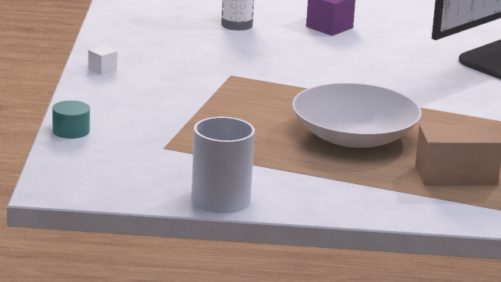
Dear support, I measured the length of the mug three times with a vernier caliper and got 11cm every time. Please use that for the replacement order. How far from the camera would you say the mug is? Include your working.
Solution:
Physical size = 11.0 cm (as stated)
Endpoints: (219, 213), (225, 117)
Size in pixels = sqrt((225 - 219)^2 + (213 - 117)^2) = 96 px
Focal length: about 1650 px
Depth = focal length * physical size / size in pixels = 1650 * 11.0 / 96 = 189.1 cm
